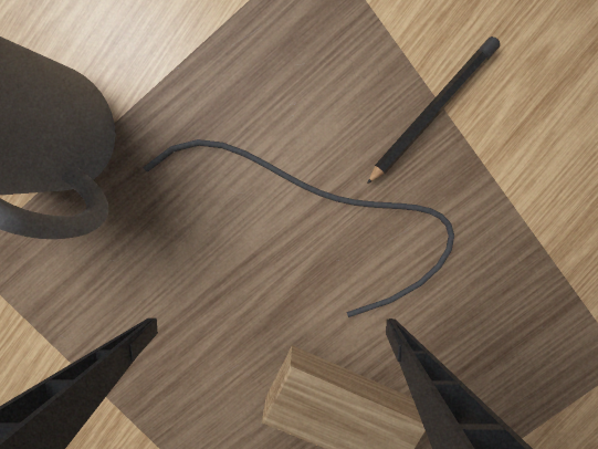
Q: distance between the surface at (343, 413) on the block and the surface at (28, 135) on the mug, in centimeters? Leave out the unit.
21.5
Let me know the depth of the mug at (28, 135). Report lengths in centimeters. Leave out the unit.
14.9
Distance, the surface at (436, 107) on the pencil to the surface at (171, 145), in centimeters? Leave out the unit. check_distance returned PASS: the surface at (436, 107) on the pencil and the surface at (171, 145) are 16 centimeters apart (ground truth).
16
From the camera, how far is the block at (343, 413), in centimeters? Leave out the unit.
20.8
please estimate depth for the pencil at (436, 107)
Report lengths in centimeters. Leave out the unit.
20
